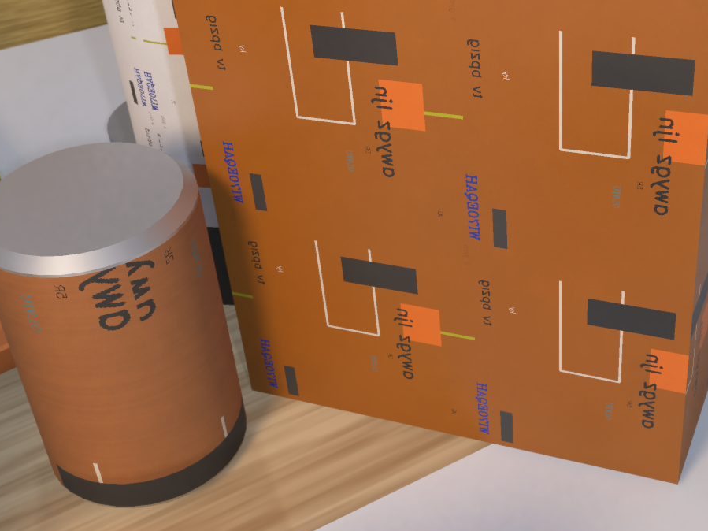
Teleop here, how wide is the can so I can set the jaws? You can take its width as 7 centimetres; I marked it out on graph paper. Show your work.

Physical span: about 7.0 cm (your figure)
No estimate is needed, so the answer is 7.0 cm.
